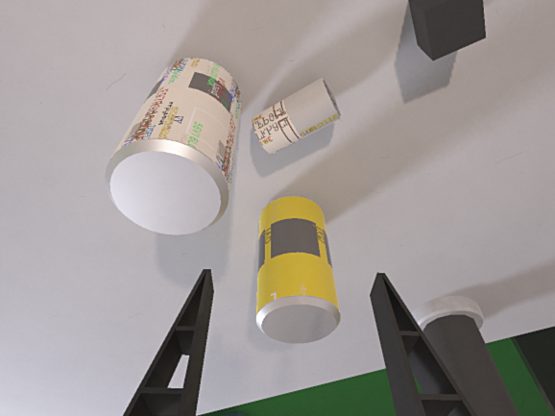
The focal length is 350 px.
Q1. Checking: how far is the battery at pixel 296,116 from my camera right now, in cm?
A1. 25.7 cm

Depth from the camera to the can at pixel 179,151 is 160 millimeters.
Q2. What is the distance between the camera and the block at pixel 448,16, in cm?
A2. 20.2 cm

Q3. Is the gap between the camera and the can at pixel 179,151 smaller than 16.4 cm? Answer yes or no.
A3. Yes

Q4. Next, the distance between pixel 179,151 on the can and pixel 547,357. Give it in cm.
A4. 148.2 cm

